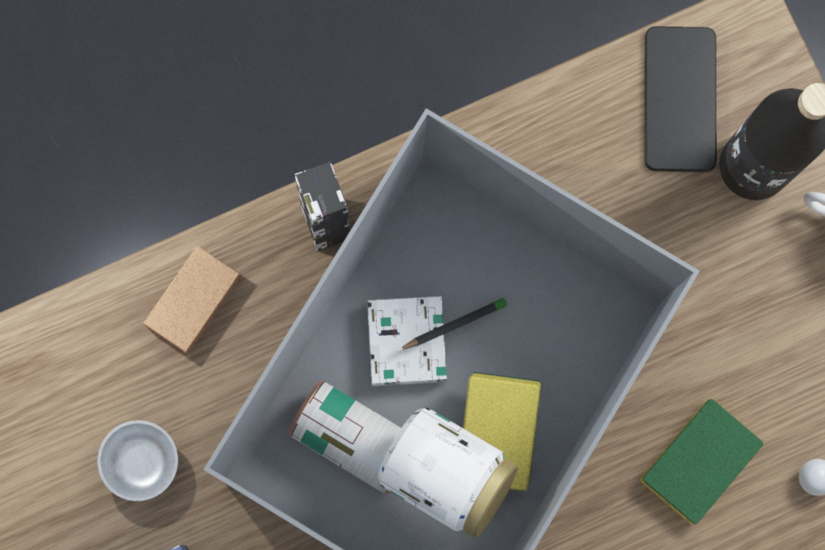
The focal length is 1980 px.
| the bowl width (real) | 0.08 m |
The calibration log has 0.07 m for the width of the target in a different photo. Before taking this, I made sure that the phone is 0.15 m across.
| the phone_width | 0.15 m |
